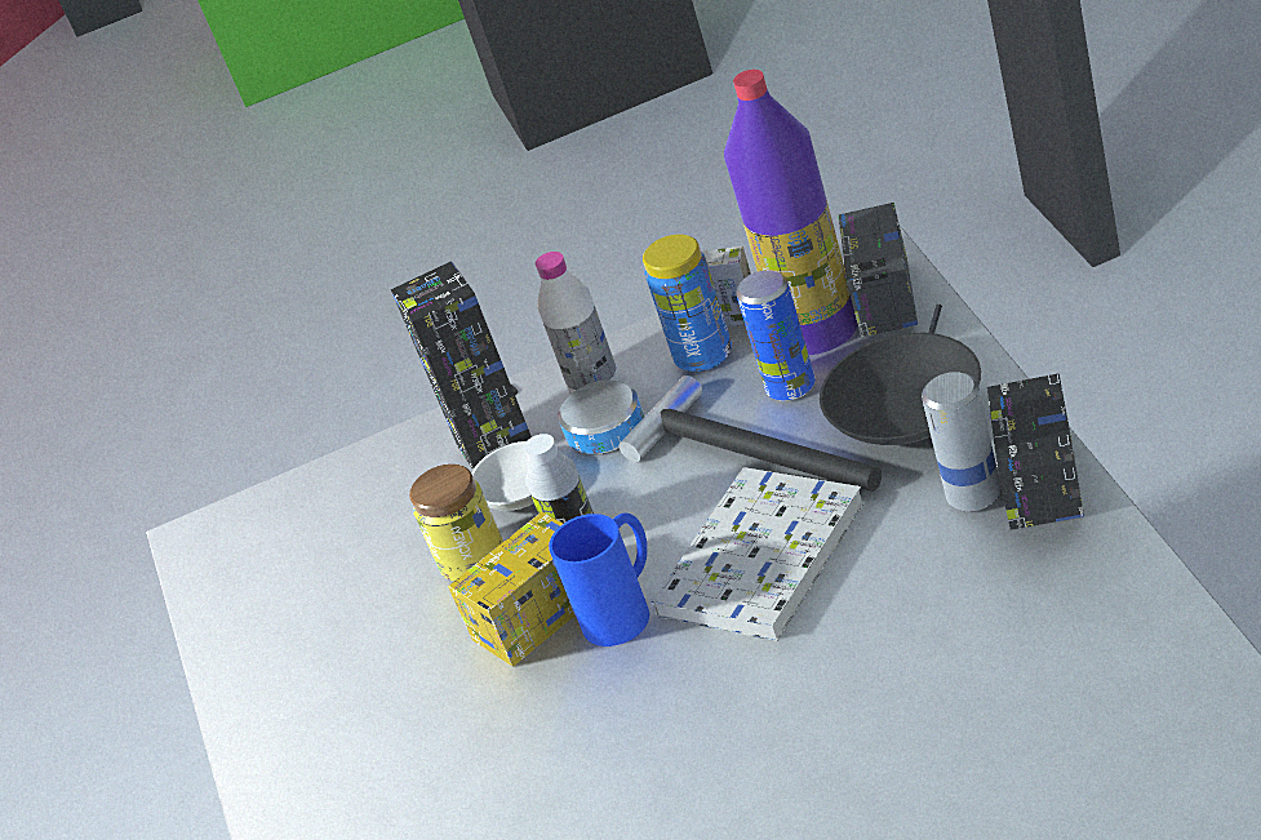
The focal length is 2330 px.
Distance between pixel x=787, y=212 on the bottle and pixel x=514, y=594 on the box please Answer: Approx. 1.6 feet.
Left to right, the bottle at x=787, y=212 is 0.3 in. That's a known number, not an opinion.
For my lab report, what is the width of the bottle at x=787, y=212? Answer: That 0.3 in doesn't fit this picture. I'd estimate 0.3 feet.
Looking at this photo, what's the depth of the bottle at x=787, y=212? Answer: Approx. 7.6 feet.
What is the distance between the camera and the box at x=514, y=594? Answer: Approx. 7.1 feet.
